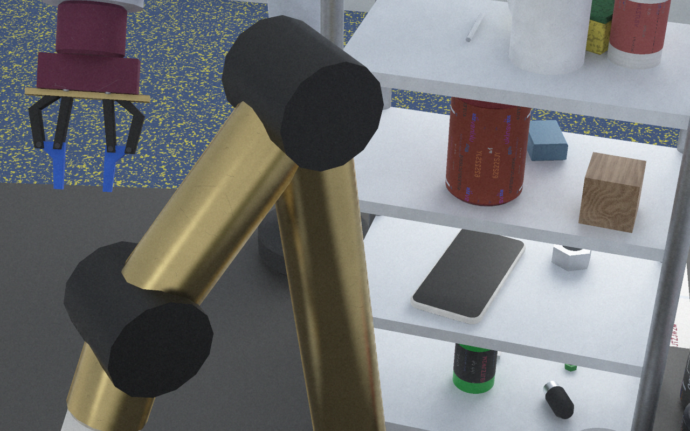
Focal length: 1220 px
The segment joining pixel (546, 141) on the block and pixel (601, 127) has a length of 2525 mm.
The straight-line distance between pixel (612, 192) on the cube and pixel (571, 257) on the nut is 200 mm.
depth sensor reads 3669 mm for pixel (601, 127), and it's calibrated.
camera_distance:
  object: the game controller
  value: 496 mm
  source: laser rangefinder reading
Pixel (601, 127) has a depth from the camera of 3669 mm.
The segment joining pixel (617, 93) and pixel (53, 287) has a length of 775 mm.
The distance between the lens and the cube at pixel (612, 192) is 1099 mm.
